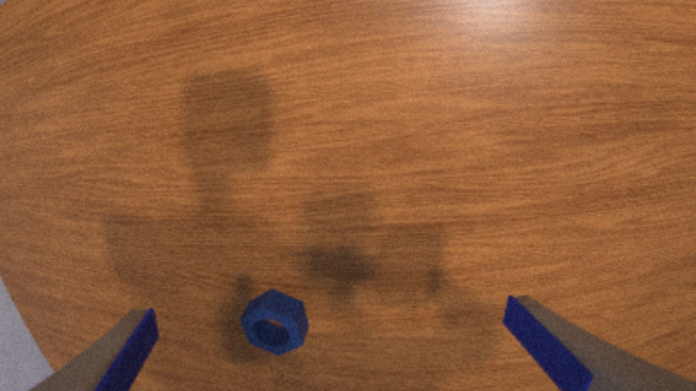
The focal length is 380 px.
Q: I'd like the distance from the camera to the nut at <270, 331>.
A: 24.8 cm
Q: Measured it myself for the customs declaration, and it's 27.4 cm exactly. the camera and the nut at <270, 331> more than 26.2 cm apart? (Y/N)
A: Y
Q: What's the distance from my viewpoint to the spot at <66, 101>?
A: 23 cm
